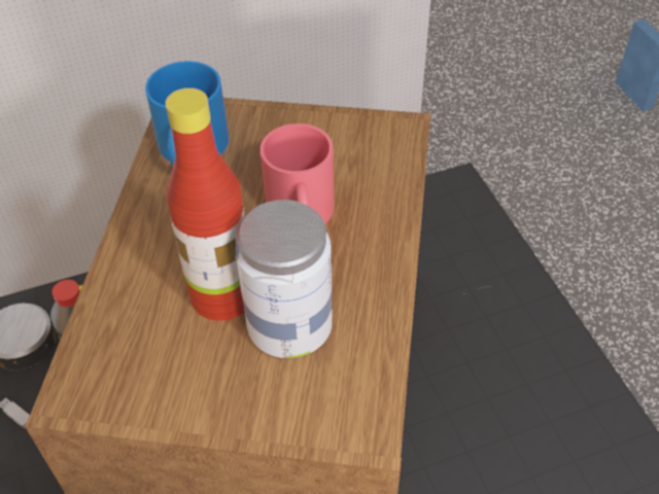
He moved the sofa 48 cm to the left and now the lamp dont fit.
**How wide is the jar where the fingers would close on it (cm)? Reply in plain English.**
My estimate is 7.3 cm.

